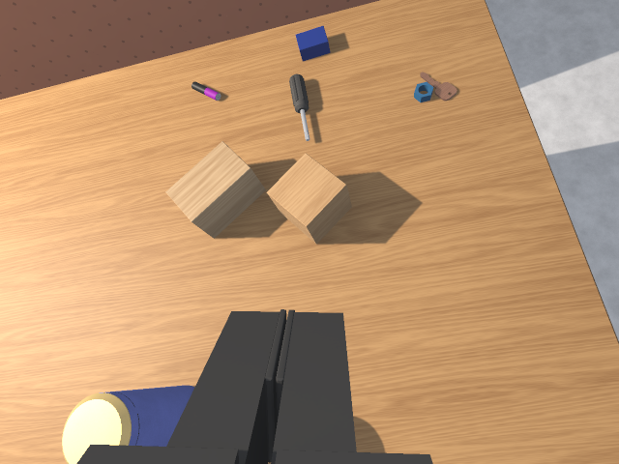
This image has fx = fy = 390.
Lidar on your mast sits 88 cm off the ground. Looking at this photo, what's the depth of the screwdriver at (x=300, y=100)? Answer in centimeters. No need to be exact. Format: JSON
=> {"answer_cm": 47}
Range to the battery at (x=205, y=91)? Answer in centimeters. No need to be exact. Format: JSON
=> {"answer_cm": 51}
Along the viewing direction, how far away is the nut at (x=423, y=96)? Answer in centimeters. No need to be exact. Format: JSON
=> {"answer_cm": 44}
